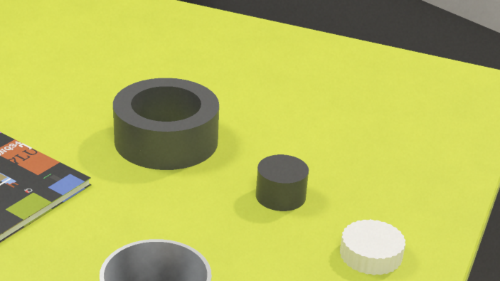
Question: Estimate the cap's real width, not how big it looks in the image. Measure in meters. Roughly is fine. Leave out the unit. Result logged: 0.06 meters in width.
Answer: 0.06

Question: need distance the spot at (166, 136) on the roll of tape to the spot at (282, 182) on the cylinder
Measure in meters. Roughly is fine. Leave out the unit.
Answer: 0.14

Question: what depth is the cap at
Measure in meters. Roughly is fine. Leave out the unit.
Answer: 0.89

